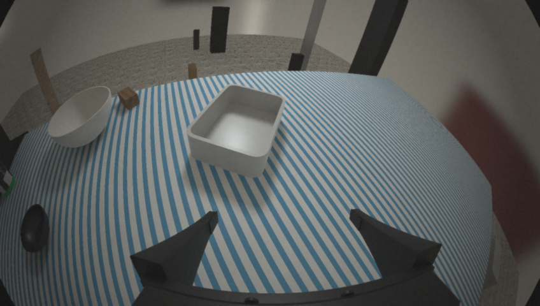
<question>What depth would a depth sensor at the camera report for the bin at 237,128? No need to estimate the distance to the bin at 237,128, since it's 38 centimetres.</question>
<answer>38 centimetres</answer>
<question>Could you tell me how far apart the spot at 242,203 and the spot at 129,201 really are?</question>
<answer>18.7 centimetres</answer>
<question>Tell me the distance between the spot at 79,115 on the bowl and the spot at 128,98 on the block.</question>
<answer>16.1 centimetres</answer>
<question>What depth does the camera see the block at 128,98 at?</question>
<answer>34.9 centimetres</answer>
